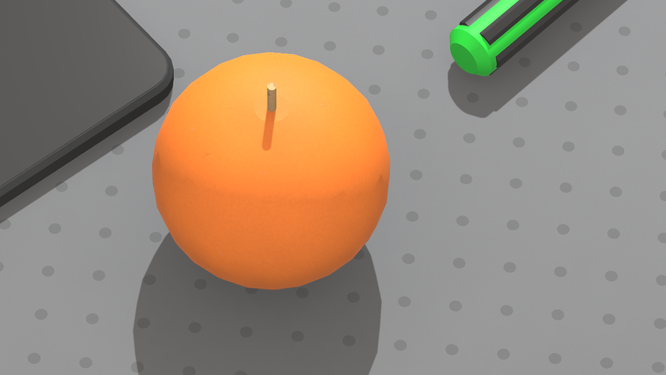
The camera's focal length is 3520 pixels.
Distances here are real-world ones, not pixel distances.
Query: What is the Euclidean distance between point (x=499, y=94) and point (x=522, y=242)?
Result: About 52mm.
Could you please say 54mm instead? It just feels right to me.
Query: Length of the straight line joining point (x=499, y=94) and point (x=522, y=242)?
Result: About 52mm.
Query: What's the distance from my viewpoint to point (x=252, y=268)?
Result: About 966mm.
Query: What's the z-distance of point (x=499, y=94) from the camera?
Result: About 1038mm.
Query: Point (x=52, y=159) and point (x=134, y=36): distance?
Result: About 49mm.
